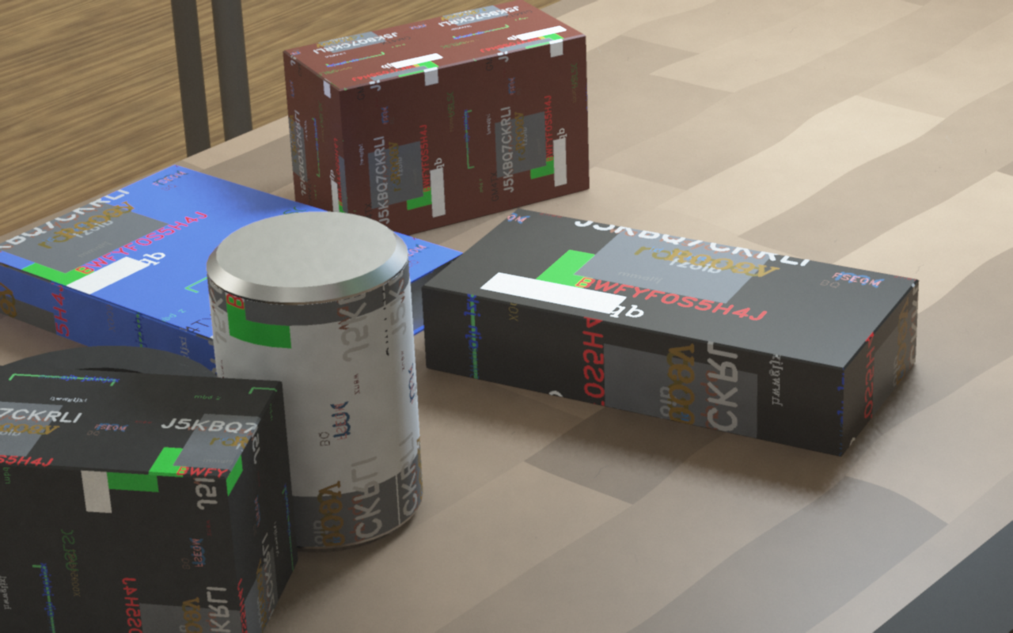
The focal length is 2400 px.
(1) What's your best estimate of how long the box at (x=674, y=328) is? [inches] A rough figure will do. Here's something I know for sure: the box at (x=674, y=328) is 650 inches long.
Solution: I think there's been a mix-up: it looks like 8 inches, not 650 inches.
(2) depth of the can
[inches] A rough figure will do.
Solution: Estimated at 34 inches.
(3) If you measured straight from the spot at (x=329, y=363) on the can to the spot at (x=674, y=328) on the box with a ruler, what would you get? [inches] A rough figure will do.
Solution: About 7 inches apart.
